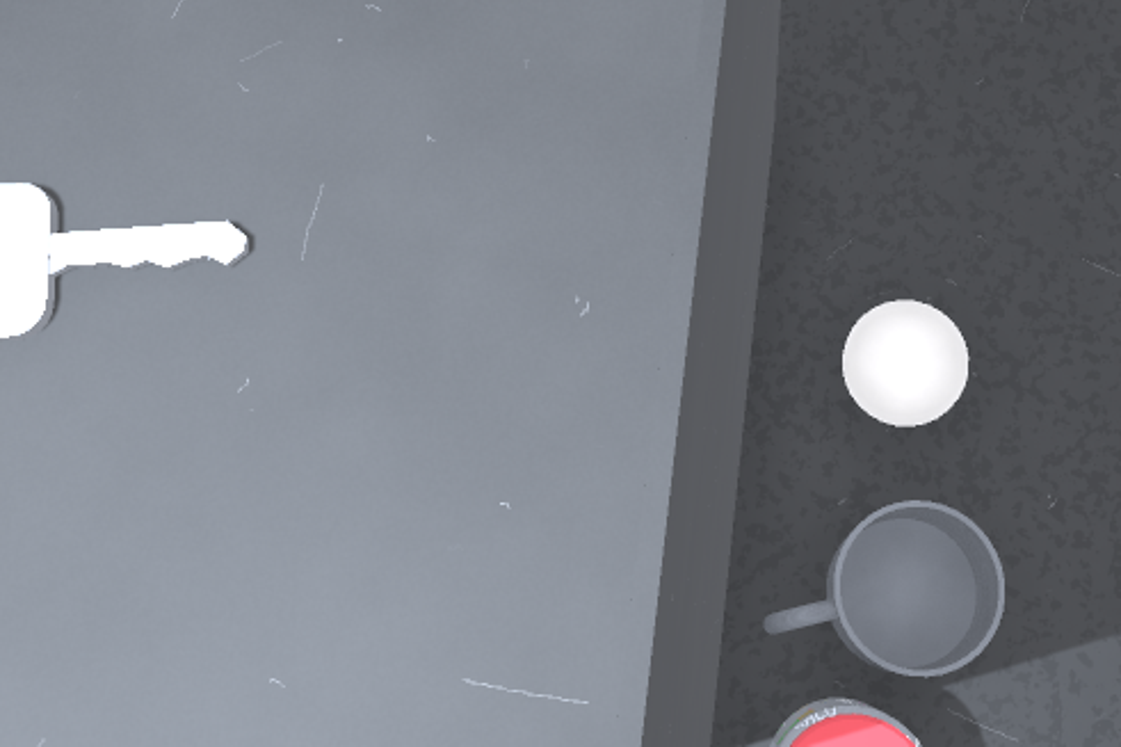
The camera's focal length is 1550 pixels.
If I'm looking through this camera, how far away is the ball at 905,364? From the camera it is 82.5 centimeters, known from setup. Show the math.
Depth = 82.5 cm (as stated)
Answer: 82.5 cm
